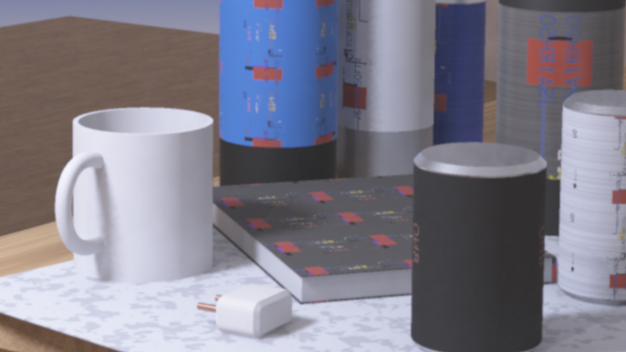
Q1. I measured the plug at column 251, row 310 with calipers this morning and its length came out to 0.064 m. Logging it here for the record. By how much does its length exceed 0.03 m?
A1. 0.034 m

